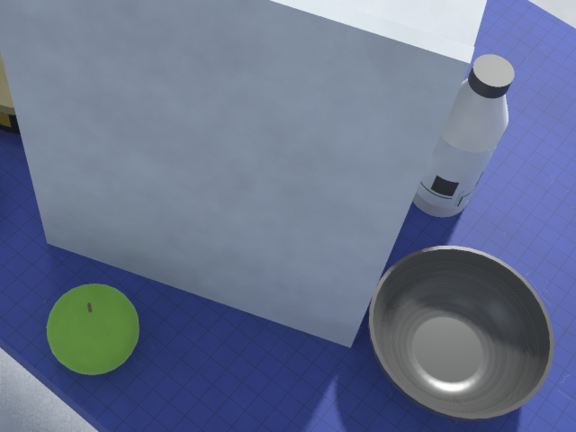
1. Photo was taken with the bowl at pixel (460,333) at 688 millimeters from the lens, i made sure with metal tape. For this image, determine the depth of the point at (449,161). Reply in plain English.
It's 684 millimeters away.
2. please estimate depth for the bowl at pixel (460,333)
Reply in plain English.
688 millimeters, as you mentioned.
